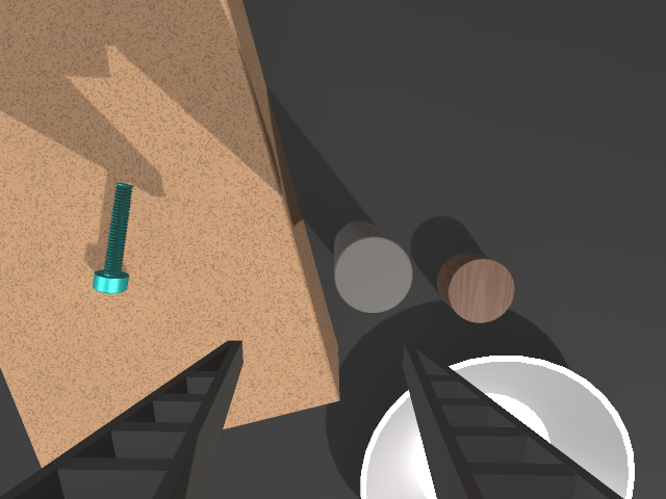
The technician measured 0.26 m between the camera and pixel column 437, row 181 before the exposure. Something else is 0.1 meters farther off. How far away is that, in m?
0.36 meters
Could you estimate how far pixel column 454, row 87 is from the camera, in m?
approximately 0.251 meters
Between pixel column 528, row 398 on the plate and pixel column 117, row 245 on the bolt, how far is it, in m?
approximately 0.276 meters
